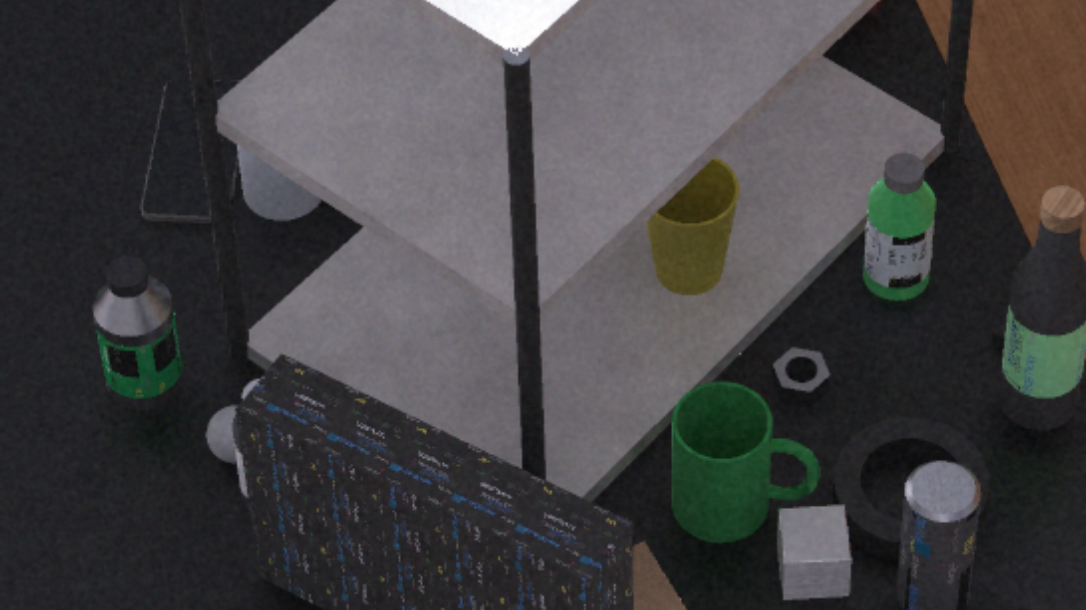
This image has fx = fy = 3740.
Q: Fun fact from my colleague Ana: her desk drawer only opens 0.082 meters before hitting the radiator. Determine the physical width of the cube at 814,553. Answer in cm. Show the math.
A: Distance ≈ 267.9 cm
Endpoints: (777, 554), (849, 550)
Size in pixels = √((849 − 777)² + (554 − 550)²) = 72 px
Actual size = distance × size in pixels / focal length = 267.9 × 72 / 3740 = 5.2 cm
